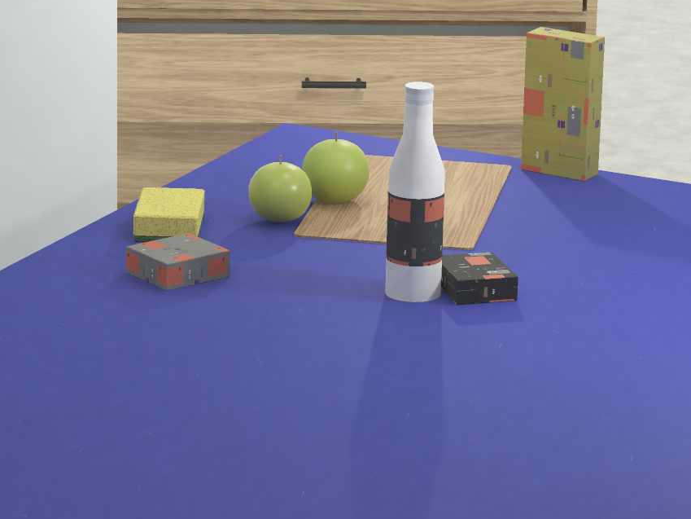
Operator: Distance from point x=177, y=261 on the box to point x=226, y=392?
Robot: Measured point to point, point x=177, y=261 on the box and point x=226, y=392 are 0.32 meters apart.
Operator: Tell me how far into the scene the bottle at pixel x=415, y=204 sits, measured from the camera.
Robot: The range from the camera to the bottle at pixel x=415, y=204 is 3.31 meters.
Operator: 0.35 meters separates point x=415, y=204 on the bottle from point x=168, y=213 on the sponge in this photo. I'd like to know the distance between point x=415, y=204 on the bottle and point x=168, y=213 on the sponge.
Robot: A string stretched from point x=415, y=204 on the bottle to point x=168, y=213 on the sponge would measure 0.35 meters.
